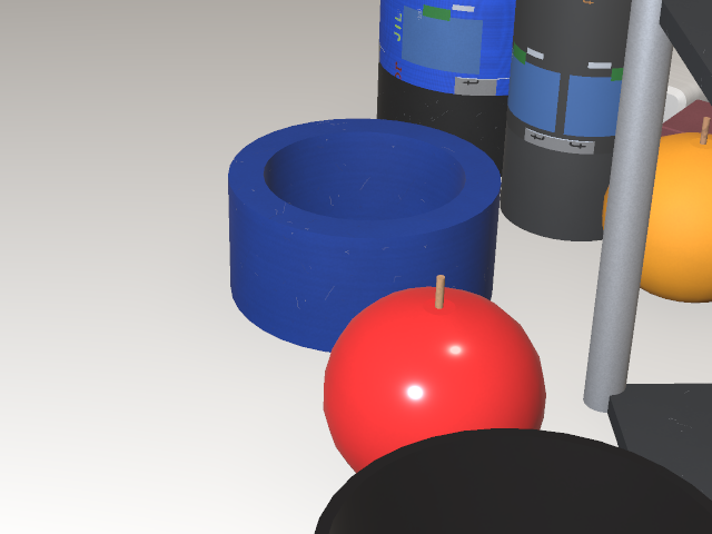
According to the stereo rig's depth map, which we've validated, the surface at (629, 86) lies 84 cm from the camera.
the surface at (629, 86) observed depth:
84 cm
